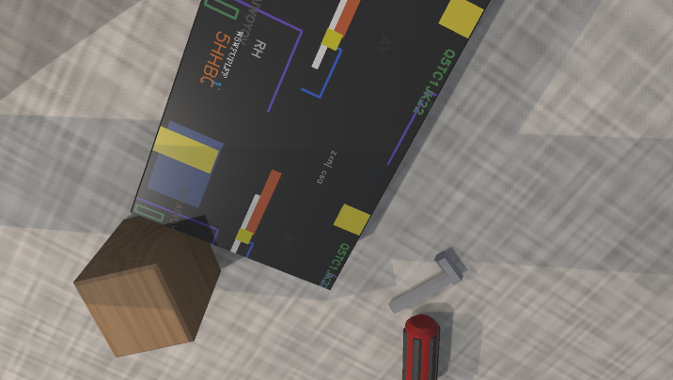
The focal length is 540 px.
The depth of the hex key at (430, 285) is 30.5 centimeters.
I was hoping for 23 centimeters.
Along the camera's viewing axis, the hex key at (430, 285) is 30.5 centimeters out.
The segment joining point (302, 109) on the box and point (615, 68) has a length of 15.2 centimeters.
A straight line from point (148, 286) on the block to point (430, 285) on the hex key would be 15.1 centimeters long.
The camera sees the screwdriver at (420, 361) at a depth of 31 centimeters.
